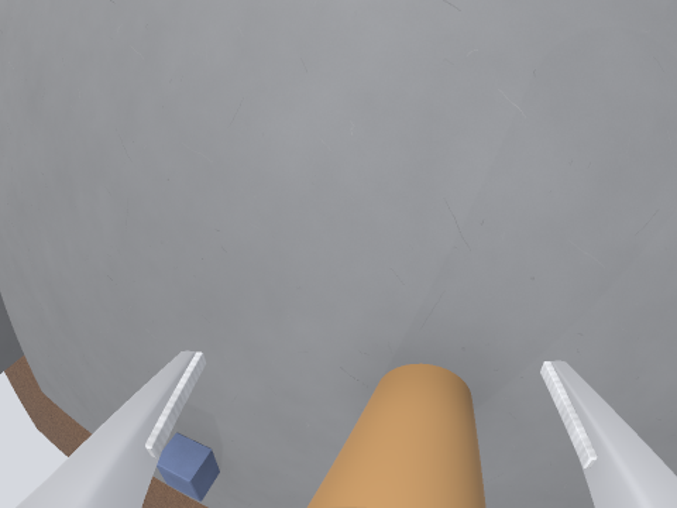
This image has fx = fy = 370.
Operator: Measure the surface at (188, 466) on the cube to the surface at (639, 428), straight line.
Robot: around 14 in
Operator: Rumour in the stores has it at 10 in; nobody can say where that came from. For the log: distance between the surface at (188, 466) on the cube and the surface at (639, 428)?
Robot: around 14 in
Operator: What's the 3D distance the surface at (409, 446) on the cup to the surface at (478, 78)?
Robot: around 5.7 in
